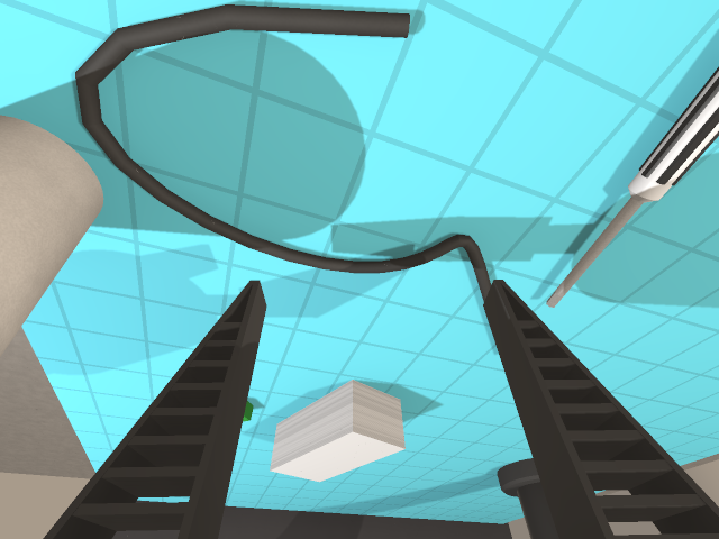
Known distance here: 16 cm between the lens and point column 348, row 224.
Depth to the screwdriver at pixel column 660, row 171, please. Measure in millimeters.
Around 132 mm
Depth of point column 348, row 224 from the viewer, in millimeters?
160 mm
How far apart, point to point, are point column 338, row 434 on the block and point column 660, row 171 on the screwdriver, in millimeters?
Around 230 mm
